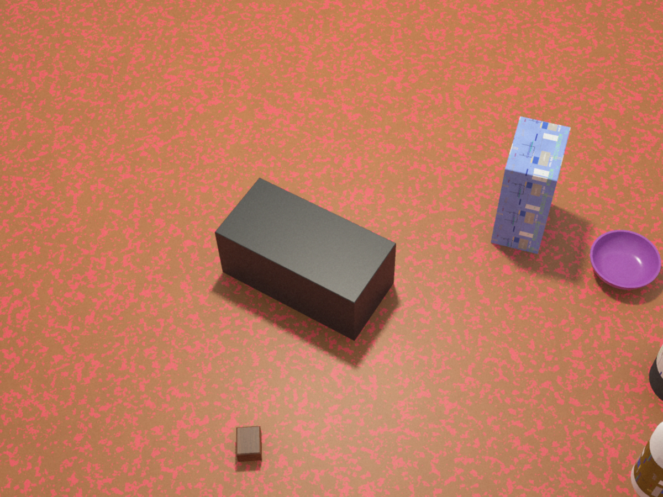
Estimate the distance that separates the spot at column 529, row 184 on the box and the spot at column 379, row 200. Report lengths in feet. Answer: 0.8 feet
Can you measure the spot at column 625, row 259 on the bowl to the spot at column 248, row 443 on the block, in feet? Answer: 1.9 feet
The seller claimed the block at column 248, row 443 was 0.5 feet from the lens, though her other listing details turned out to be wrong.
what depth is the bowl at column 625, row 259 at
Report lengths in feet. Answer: 4.5 feet
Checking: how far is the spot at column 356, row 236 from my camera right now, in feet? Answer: 4.2 feet
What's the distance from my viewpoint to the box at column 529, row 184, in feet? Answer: 4.1 feet
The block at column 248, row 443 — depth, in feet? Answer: 4 feet
